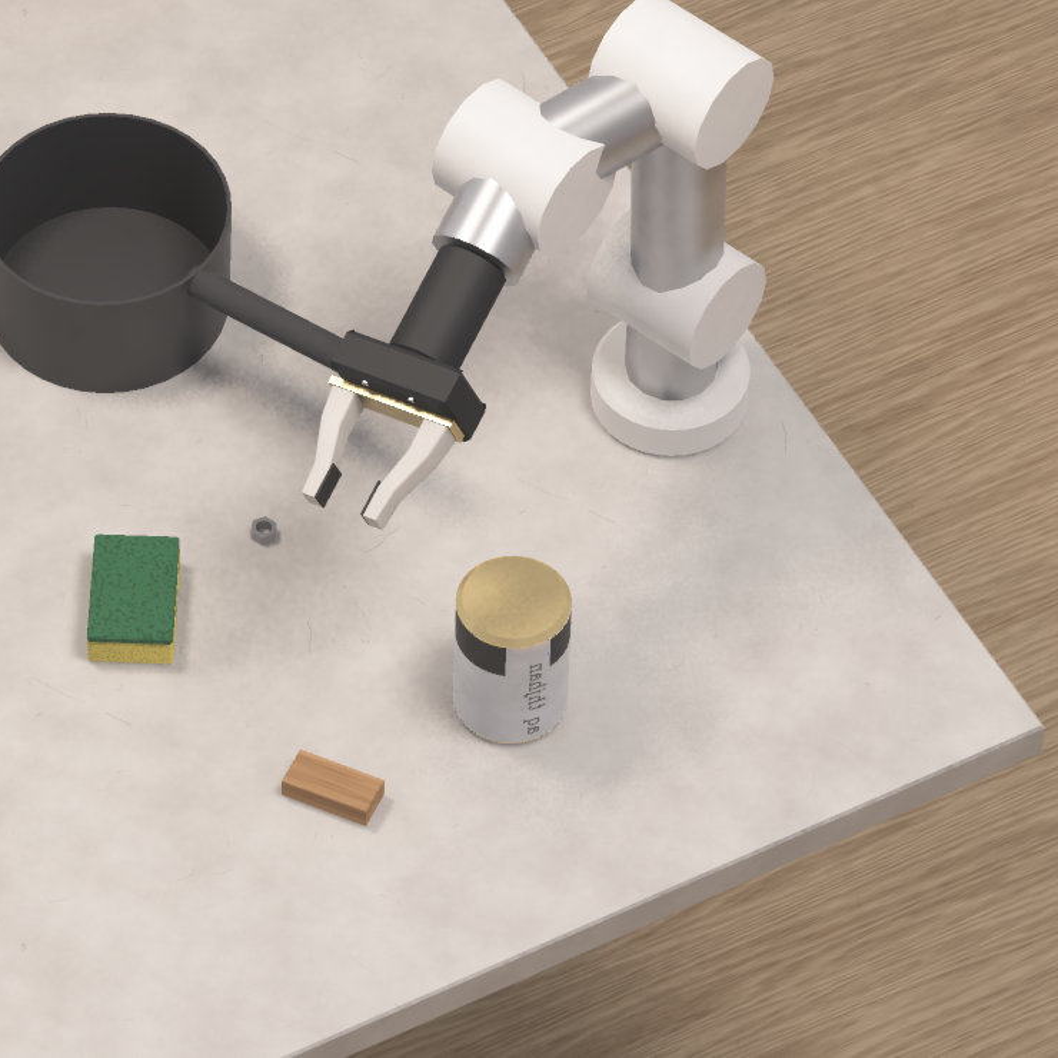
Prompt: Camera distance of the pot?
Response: Looks like 4.86 m.

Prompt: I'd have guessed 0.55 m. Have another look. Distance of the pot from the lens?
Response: Approximately 4.86 m.

